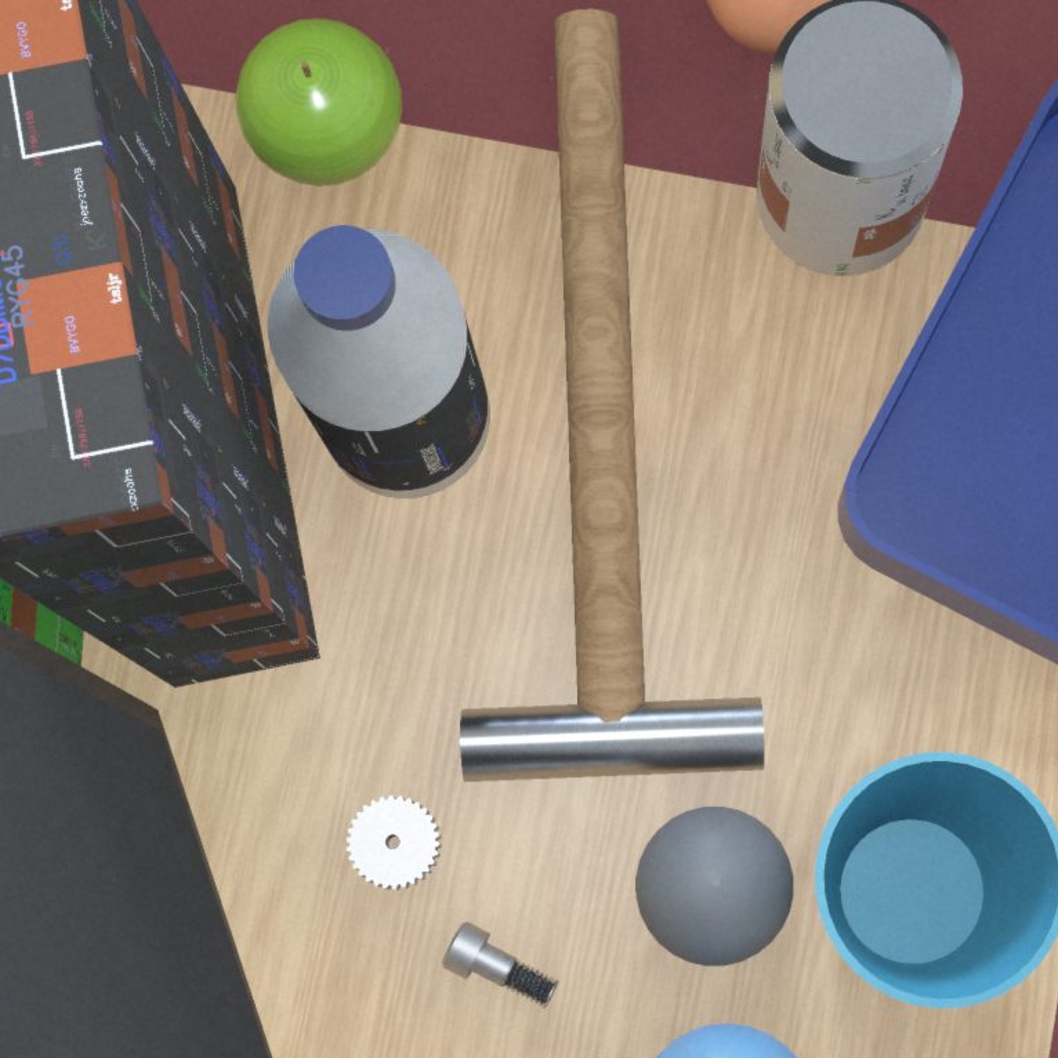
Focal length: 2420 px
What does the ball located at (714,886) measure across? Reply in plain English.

It's about 5.5 cm across.

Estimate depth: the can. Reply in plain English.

Approximately 81.8 cm.

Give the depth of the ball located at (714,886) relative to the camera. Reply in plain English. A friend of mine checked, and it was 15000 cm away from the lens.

Roughly 83.6 cm. The 15000 cm figure must have the wrong number or unit.

